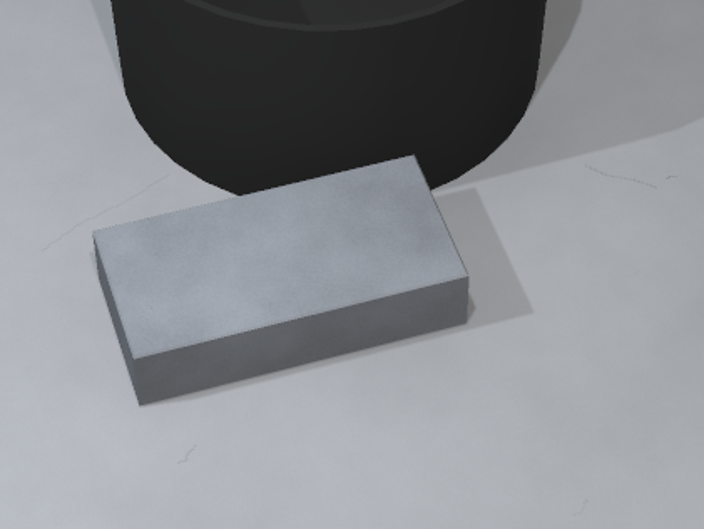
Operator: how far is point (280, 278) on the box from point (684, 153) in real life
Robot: Close to 0.175m.
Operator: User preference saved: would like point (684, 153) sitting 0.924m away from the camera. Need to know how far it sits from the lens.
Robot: It's 0.89m away.
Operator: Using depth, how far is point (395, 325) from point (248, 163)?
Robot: Estimated: 0.087m.
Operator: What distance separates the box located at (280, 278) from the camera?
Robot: Its depth is about 0.814m.
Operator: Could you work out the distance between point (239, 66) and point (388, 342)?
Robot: My estimate is 0.111m.
